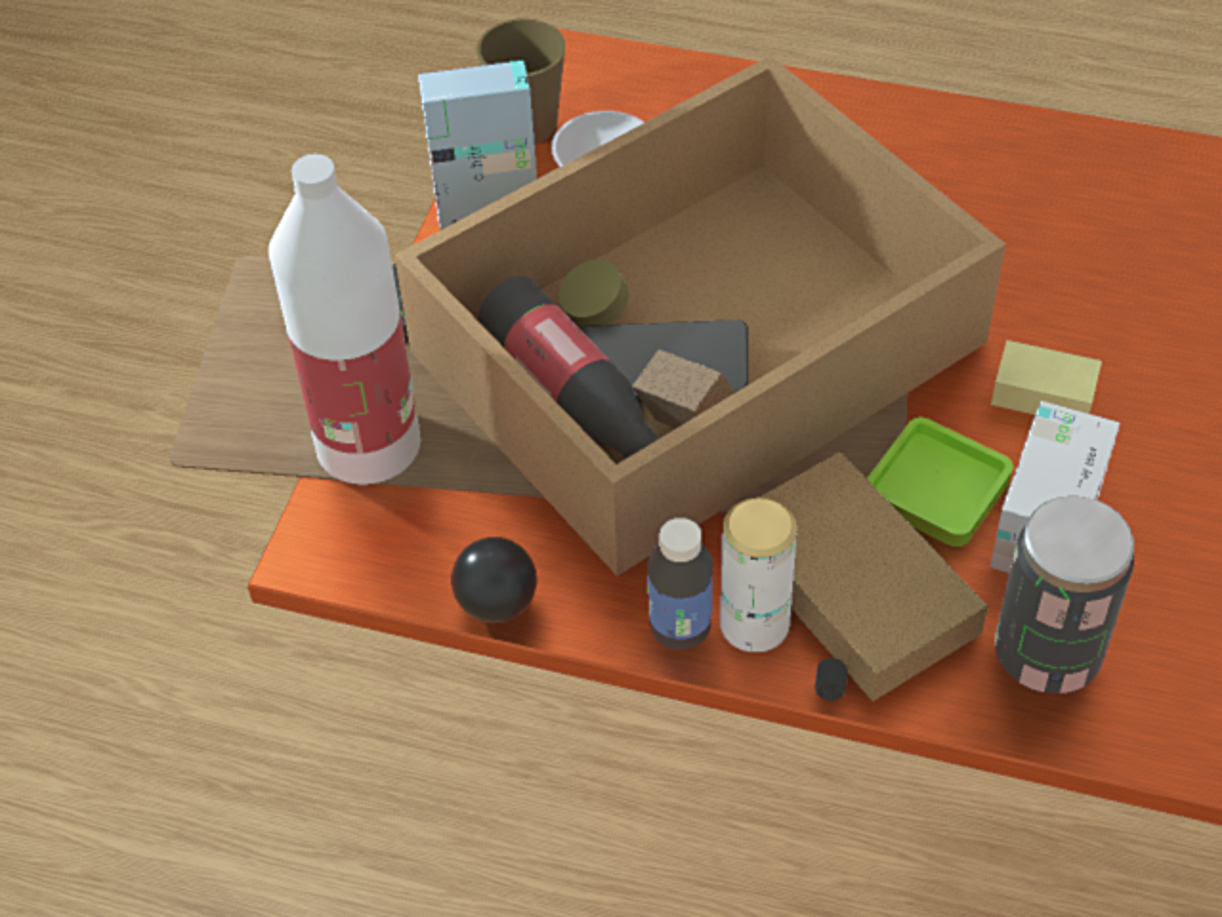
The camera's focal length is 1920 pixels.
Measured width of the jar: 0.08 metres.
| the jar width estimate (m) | 0.08 |
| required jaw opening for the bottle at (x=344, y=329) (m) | 0.09 |
